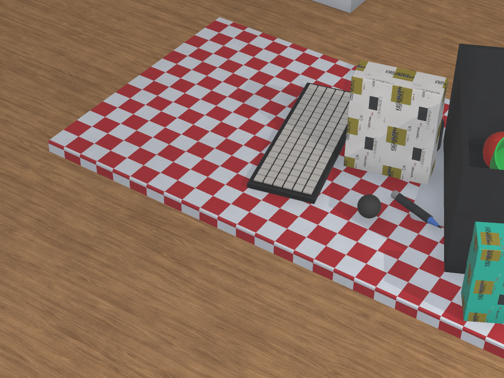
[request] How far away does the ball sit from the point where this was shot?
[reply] Maybe 1.85 metres.
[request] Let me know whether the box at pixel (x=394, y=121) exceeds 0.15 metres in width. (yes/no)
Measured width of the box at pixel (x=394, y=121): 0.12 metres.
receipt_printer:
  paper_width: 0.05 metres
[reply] no
